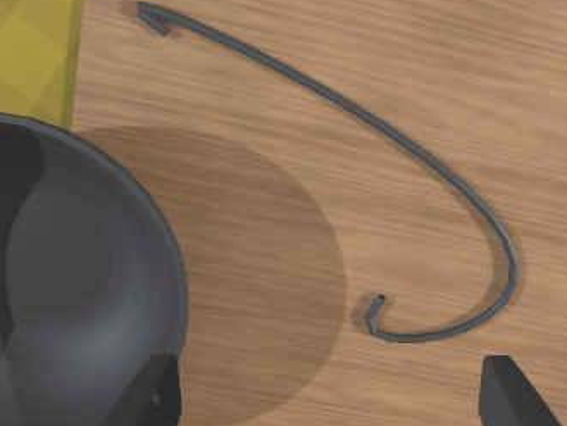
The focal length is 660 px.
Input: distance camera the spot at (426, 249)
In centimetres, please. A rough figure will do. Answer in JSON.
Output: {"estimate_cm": 30}
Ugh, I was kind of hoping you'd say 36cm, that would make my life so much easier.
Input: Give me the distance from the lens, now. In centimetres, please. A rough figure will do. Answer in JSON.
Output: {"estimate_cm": 30}
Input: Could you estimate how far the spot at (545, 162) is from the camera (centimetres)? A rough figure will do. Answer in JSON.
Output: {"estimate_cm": 28}
